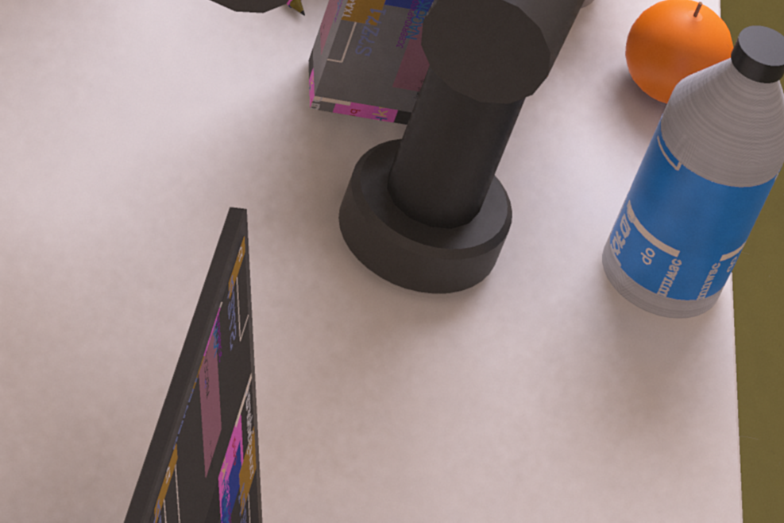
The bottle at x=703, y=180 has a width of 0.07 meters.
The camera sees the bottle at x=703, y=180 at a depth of 1.93 meters.
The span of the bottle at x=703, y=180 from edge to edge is 0.07 meters.
